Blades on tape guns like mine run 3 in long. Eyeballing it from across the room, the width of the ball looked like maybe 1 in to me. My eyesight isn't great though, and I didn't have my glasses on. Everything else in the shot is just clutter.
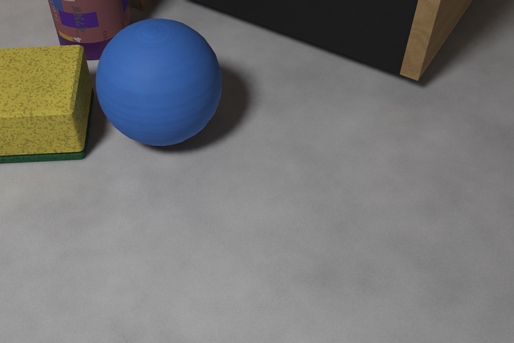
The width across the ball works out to 3 in.
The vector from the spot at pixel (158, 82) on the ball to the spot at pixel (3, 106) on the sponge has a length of 4 in.
